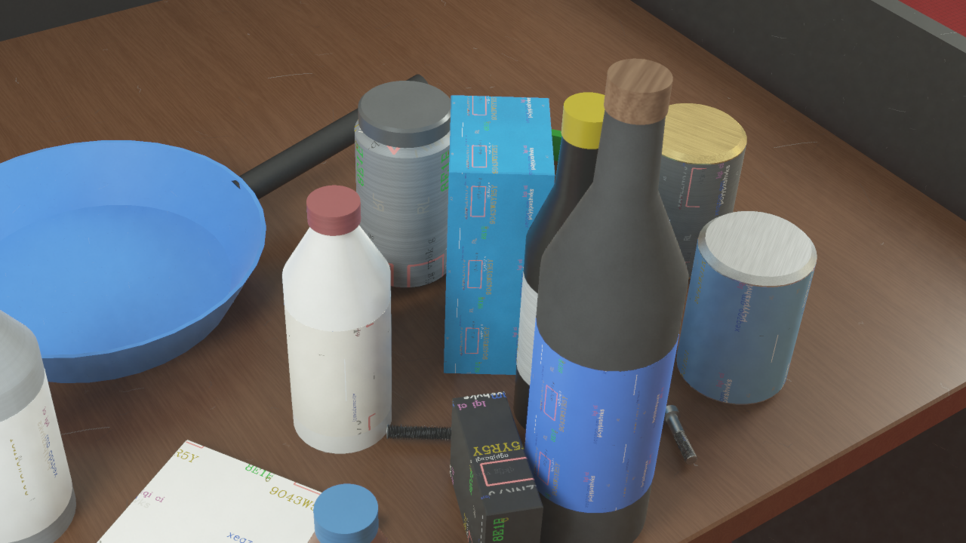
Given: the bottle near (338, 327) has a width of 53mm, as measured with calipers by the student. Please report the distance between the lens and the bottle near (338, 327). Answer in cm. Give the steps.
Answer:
True size: about 5.3 cm (your figure)
Opposite edges: (285, 320), (390, 319)
Size in pixels = sqrt((390 - 285)^2 + (320 - 319)^2) = 105 px
Focal length: about 1310 px
Depth = focal length * true size / size in pixels = 1310 * 5.3 / 105 = 66.1 cm
